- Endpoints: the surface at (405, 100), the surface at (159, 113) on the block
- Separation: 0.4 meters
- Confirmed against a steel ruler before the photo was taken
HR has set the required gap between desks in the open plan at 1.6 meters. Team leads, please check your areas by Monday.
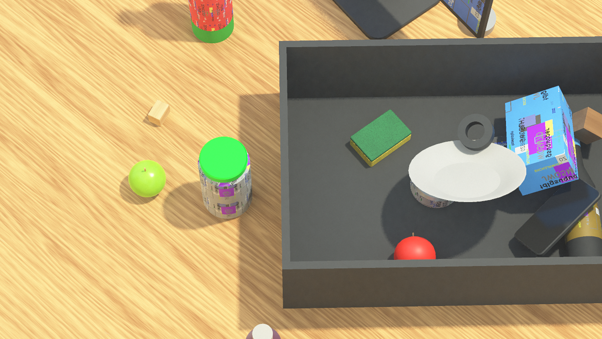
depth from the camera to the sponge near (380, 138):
1.9 meters
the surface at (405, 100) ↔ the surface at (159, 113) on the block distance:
0.4 meters
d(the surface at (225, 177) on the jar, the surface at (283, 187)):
0.1 meters
